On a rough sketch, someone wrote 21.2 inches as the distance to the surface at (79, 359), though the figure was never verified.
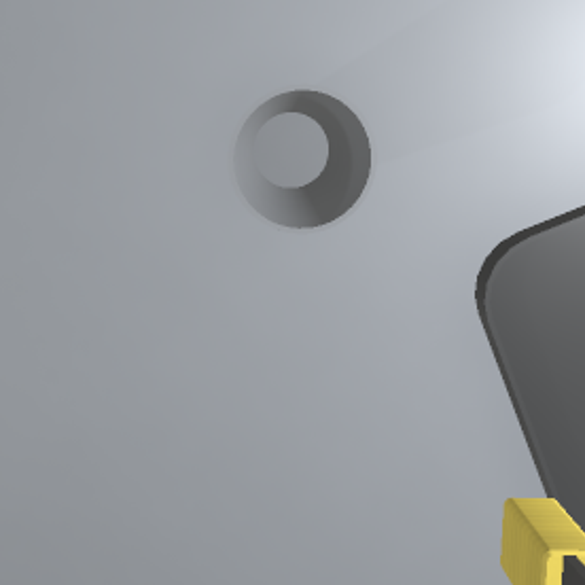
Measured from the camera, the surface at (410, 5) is 18.7 inches away.
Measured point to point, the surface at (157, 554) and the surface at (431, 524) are 7.7 inches apart.
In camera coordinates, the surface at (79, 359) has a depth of 20.2 inches.
